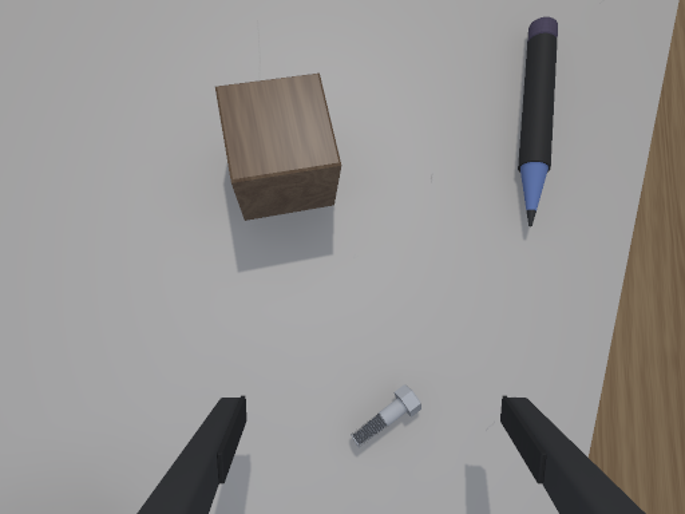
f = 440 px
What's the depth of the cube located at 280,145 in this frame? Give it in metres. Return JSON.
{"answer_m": 0.152}
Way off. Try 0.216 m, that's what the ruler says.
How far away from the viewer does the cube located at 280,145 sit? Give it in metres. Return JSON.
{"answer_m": 0.216}
